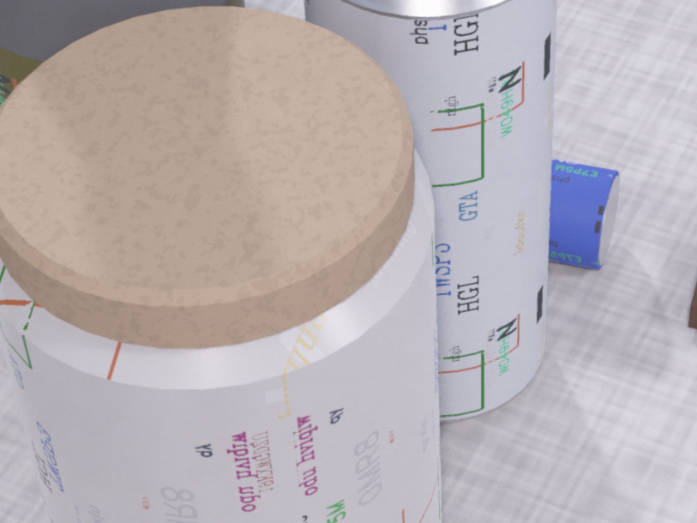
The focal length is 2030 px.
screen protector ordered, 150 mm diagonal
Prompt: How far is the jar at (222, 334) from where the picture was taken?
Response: approximately 354 mm

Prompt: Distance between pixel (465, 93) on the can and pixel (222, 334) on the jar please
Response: approximately 87 mm

